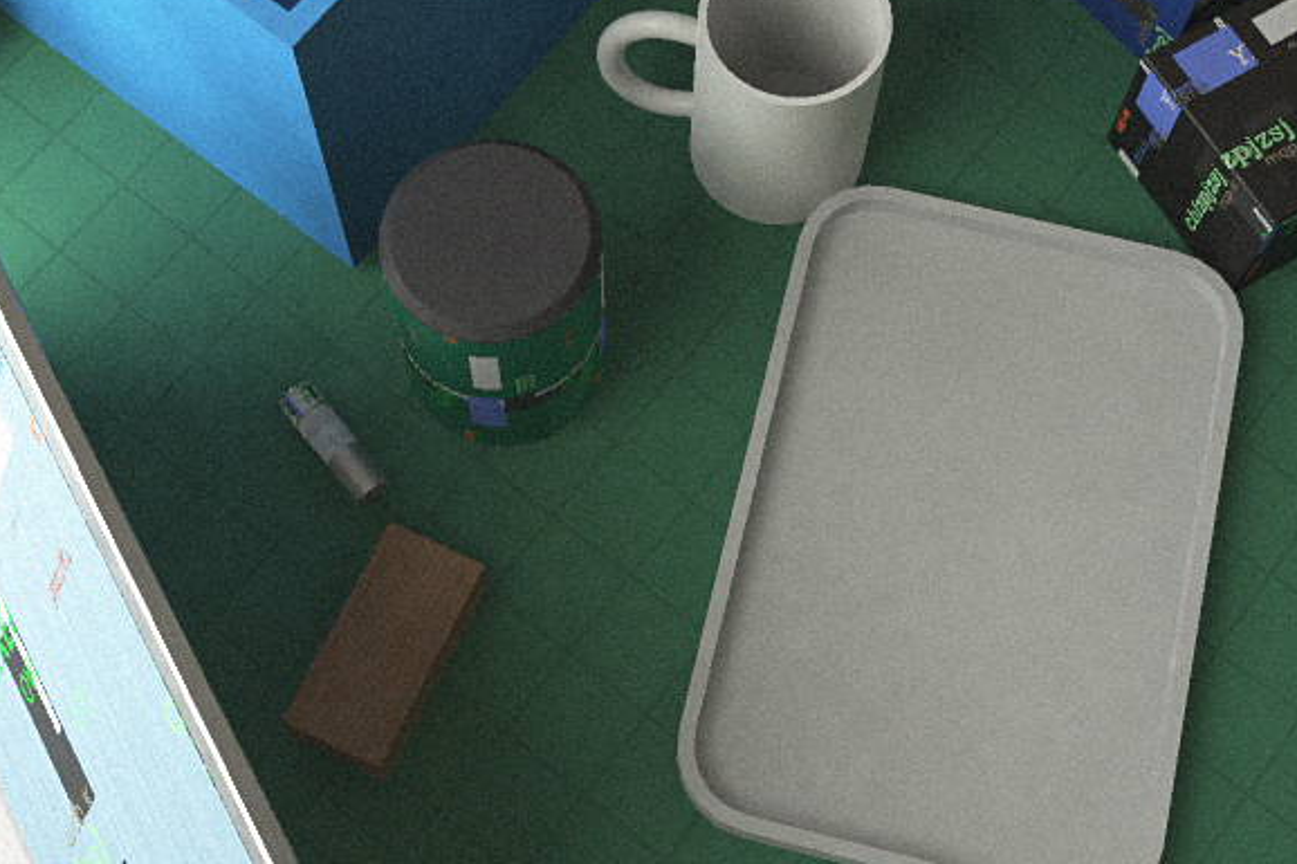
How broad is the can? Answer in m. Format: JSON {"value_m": 0.07}
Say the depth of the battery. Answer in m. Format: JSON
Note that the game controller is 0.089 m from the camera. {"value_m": 0.793}
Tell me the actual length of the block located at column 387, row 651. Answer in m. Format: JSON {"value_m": 0.08}
